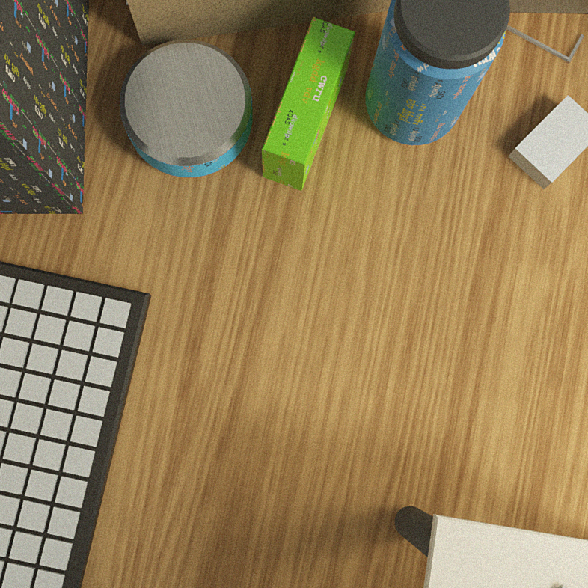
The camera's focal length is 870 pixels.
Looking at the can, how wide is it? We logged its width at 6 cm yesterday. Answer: 6 cm
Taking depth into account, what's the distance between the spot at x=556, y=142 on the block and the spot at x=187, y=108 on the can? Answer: Roughly 17.4 cm
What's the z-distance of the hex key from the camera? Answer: Roughly 43 cm
